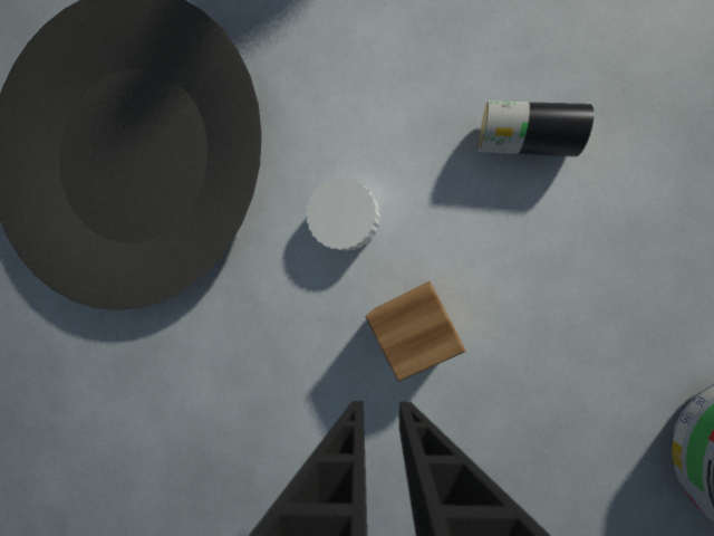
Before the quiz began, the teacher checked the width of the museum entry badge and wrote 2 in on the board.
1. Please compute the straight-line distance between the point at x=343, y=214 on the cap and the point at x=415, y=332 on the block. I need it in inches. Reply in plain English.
Around 3.1 in.
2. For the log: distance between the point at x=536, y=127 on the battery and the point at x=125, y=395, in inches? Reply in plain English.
I get 12.4 in.
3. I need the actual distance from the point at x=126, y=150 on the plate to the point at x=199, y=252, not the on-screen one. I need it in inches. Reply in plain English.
Around 3.9 in, point to point.
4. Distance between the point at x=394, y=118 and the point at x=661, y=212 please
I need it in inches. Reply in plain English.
Somewhere around 6.1 in.
